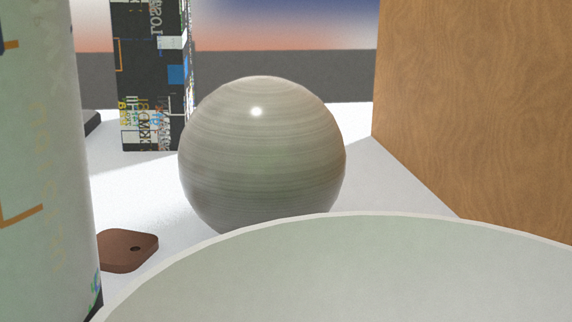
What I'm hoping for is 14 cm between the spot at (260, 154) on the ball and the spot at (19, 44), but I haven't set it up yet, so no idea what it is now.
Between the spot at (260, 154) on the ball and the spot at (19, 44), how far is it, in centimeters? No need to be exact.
11 cm

